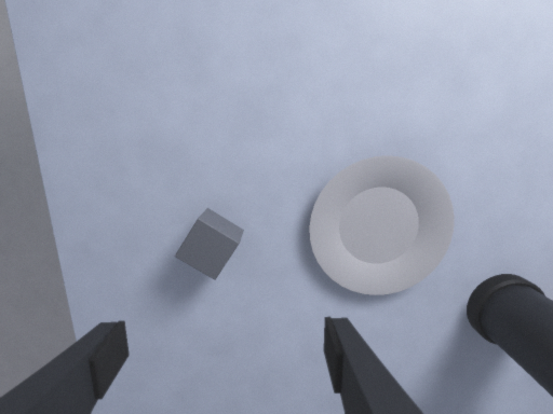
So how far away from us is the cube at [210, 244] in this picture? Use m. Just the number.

0.334

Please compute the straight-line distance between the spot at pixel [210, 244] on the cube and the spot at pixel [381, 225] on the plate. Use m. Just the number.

0.201

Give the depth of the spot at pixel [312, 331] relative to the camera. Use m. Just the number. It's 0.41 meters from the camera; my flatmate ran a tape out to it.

0.41

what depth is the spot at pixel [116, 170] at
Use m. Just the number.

0.364

